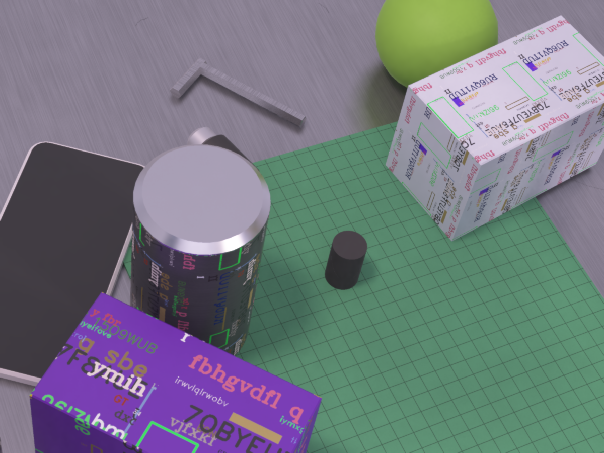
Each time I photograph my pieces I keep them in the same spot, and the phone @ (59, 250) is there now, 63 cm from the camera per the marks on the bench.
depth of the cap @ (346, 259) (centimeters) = 62.1
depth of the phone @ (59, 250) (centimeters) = 63
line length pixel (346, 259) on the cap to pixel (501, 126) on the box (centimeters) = 10.2
